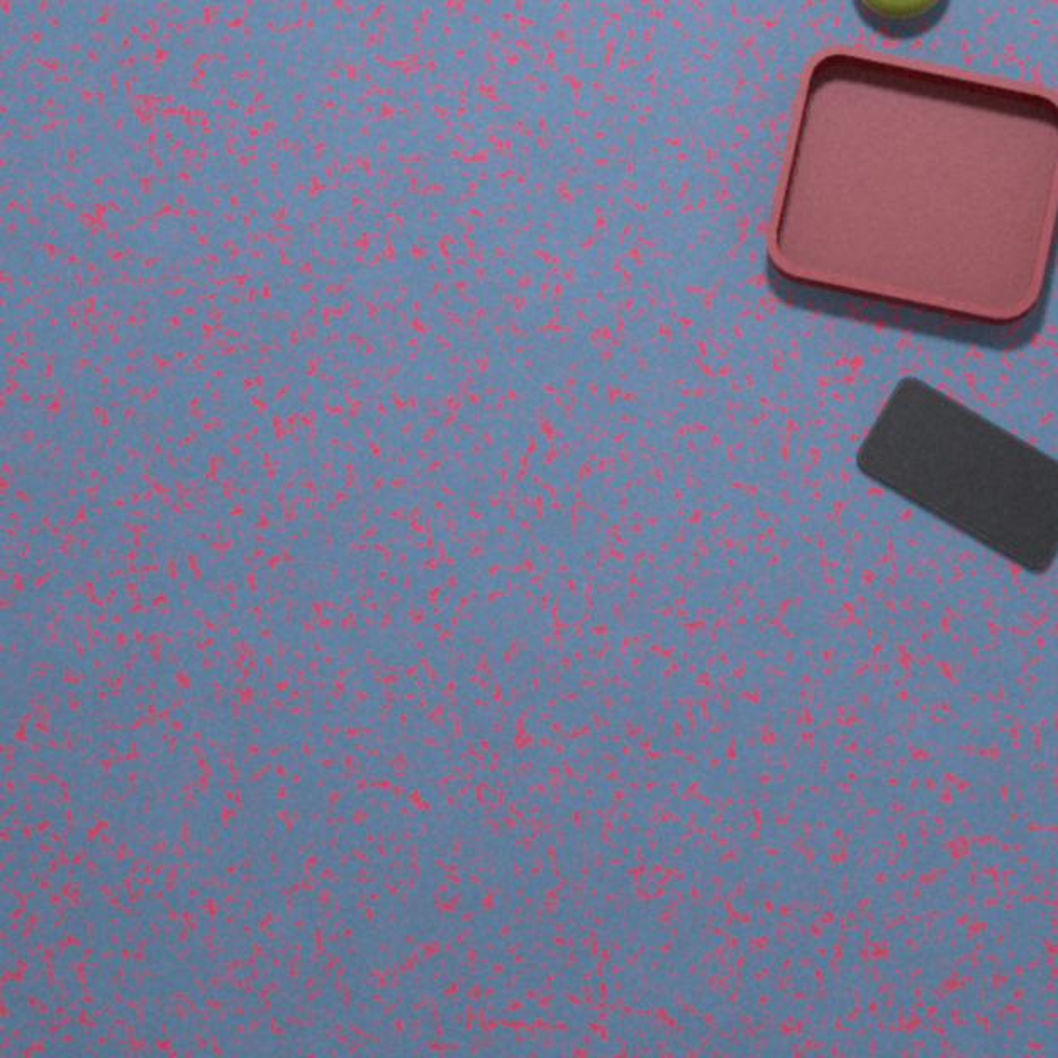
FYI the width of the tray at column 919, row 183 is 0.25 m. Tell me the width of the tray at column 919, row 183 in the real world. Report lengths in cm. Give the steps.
True size = 25.0 cm (your figure)
There's nothing to calculate: the width is 25.0 cm.
